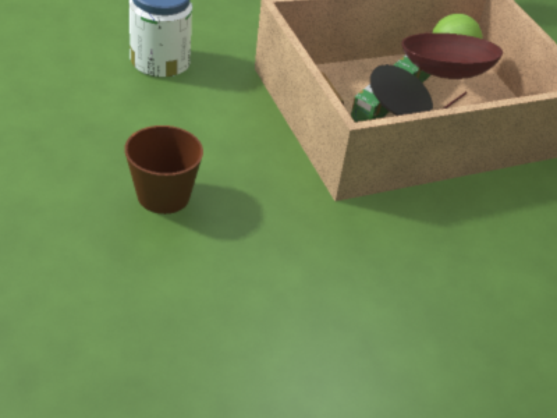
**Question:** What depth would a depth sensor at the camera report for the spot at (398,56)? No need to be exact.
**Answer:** 137 cm.

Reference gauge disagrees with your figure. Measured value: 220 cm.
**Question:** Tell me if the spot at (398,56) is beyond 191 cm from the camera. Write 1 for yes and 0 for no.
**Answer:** 1

